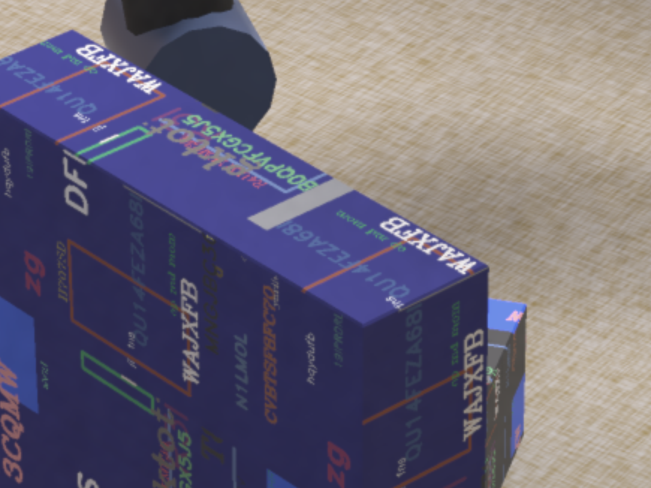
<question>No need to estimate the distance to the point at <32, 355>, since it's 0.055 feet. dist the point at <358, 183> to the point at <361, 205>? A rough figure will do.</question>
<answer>2 feet</answer>
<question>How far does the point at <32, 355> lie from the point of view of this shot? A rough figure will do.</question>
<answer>That 0.055 feet doesn't fit this picture. I'd estimate 5 feet.</answer>
